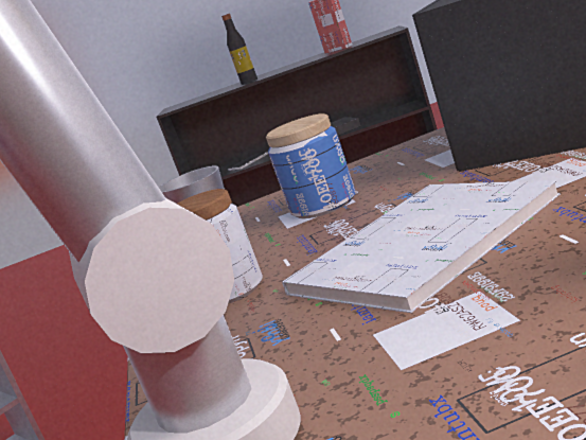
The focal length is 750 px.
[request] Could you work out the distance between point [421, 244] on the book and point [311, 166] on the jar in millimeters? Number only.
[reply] 249
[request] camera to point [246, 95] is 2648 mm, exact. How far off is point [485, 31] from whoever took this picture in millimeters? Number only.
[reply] 821
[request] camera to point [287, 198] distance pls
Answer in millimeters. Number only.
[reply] 931
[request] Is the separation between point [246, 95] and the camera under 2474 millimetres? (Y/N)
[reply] N
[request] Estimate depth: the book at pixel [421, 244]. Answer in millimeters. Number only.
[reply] 681
